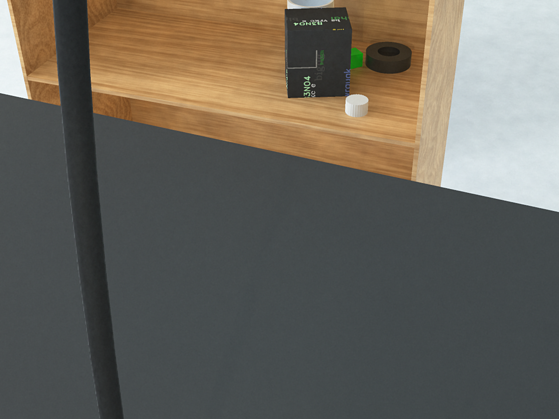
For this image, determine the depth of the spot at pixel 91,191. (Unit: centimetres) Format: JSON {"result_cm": 24.1}
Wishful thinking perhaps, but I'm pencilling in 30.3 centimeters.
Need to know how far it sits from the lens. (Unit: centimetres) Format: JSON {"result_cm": 24.1}
